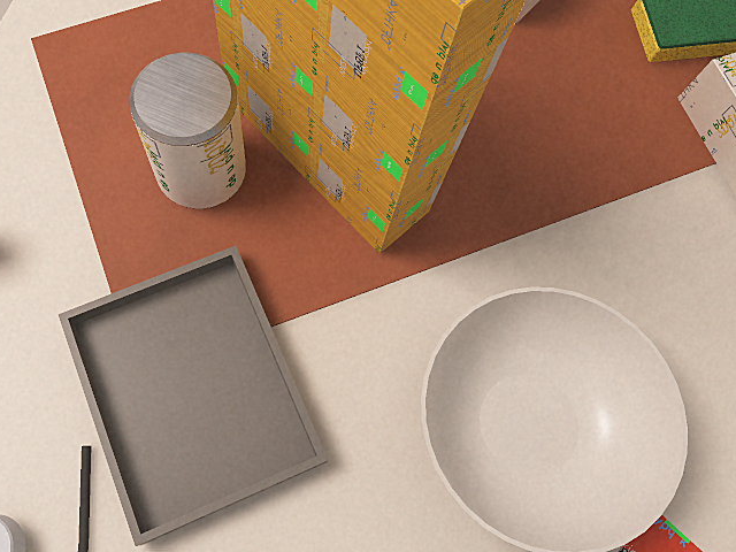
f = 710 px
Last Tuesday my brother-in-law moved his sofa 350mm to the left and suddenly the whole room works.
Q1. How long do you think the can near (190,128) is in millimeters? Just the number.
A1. 121

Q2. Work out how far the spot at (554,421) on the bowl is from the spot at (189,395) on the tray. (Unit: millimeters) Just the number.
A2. 271

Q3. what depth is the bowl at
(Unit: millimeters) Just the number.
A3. 525

